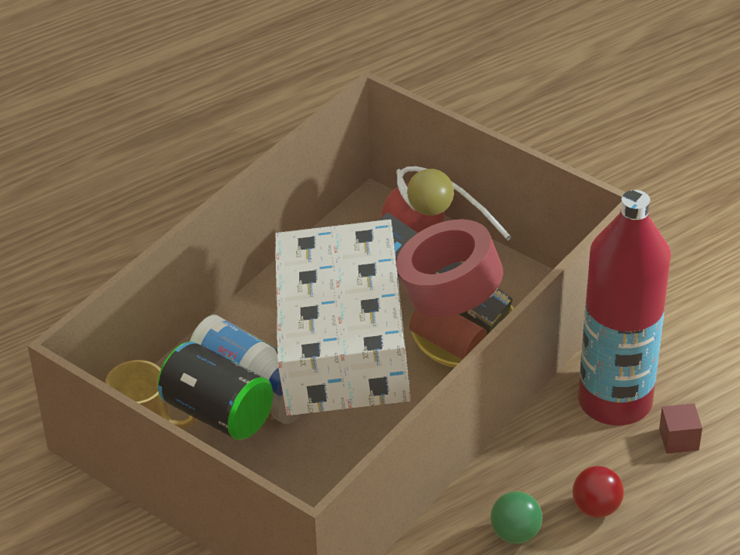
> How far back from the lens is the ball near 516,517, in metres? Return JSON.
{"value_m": 2.13}
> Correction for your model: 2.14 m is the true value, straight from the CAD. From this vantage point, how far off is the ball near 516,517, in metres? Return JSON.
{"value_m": 2.14}
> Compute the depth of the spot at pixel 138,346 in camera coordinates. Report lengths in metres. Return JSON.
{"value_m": 2.33}
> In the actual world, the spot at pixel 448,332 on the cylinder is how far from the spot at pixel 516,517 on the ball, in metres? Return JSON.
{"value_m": 0.27}
